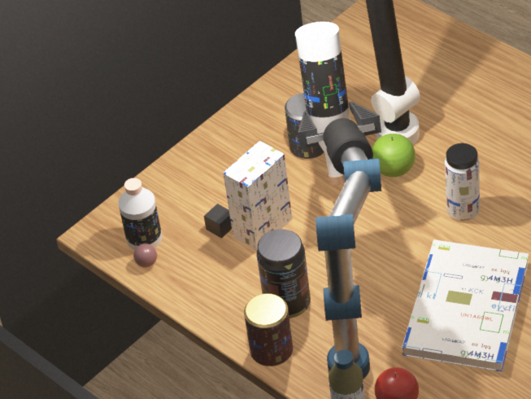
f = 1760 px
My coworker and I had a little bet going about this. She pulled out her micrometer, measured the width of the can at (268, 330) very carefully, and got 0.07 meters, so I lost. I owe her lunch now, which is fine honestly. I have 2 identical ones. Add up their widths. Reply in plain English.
It works out to 0.14 meters.
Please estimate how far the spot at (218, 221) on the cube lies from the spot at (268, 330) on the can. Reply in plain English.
The distance from the spot at (218, 221) on the cube to the spot at (268, 330) on the can is 0.33 meters.
